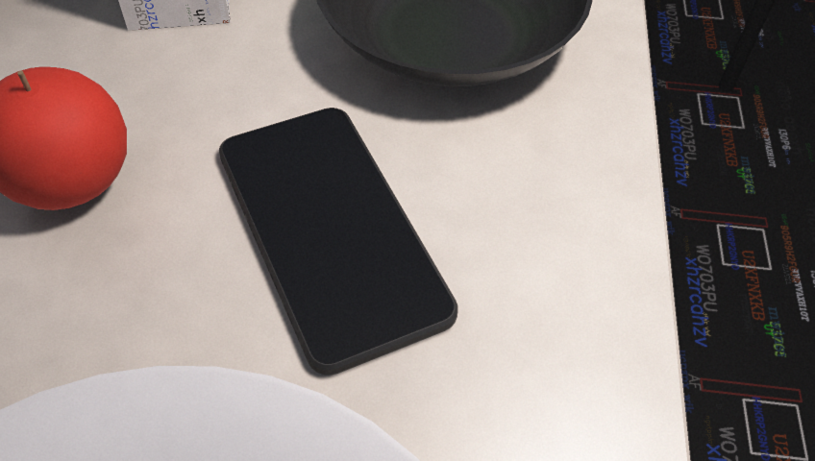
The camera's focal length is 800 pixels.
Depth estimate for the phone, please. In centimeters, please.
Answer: 38.7
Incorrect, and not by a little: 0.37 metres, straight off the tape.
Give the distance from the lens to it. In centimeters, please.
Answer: 37
